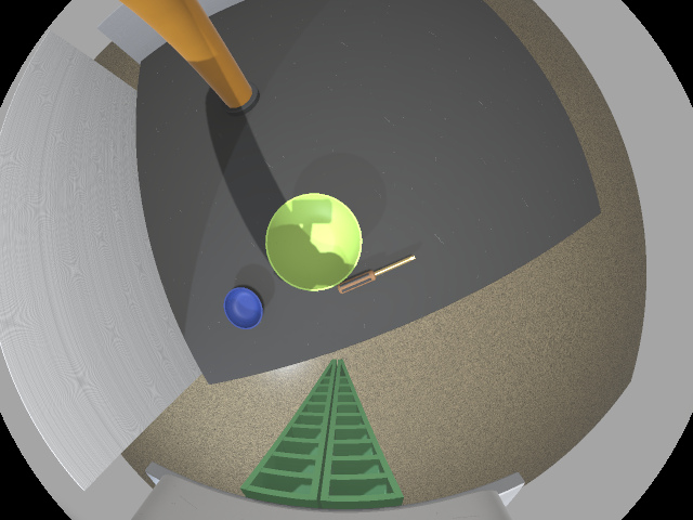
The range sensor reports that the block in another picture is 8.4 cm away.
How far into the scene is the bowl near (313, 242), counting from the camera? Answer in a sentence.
The range from the camera to the bowl near (313, 242) is 43.7 cm.
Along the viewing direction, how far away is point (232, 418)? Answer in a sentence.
In camera coordinates, point (232, 418) has a depth of 145.1 cm.
